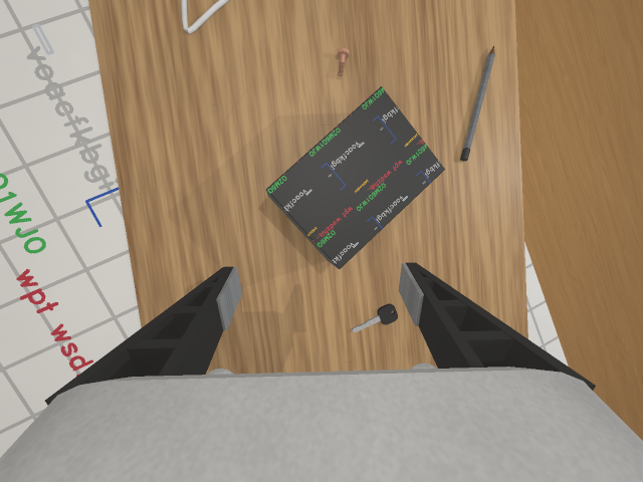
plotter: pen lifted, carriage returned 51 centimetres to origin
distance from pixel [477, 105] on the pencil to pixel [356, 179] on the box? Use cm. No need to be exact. 18 centimetres
